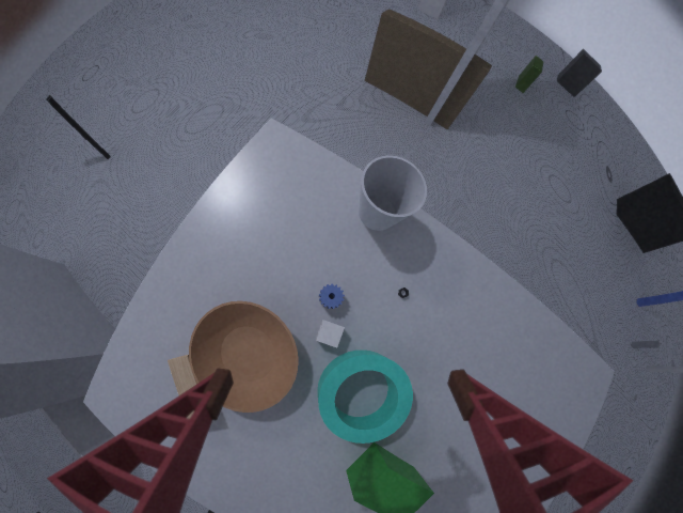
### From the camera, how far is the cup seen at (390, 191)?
386 mm

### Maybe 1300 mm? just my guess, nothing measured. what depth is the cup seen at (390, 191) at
386 mm

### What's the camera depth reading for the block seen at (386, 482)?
252 mm

